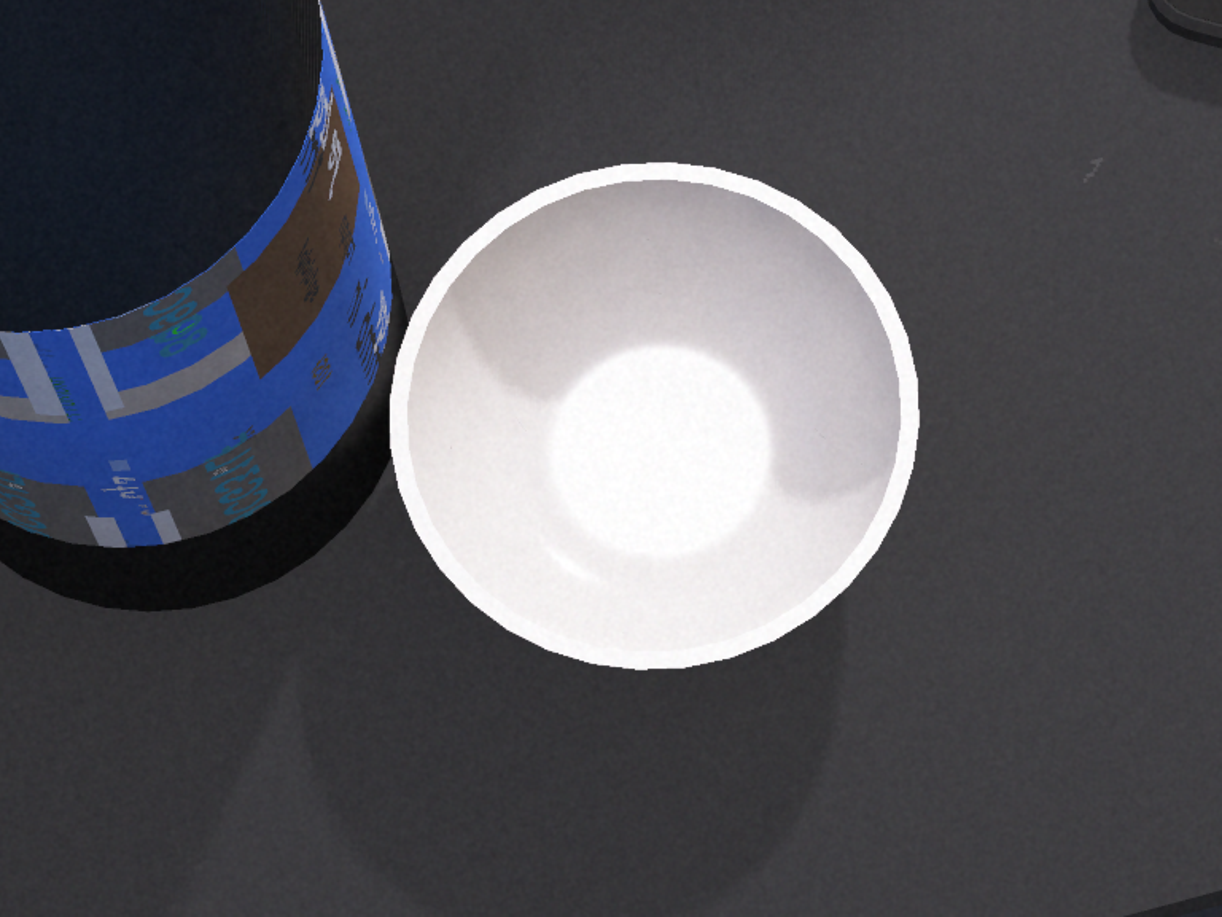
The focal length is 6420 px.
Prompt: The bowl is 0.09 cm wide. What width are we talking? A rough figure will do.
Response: I think there's been a mix-up: it looks like 0.09 m, not 0.09 cm.

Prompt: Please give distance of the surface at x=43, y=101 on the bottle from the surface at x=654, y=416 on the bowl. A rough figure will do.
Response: The distance is about 0.25 m.

